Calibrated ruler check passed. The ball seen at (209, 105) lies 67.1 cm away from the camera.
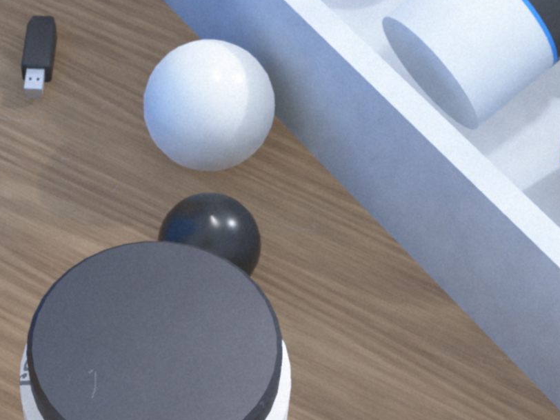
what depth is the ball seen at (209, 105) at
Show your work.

Depth ≈ 67.1 cm (from the question)
No estimate is needed, so the answer is 67.1 cm.
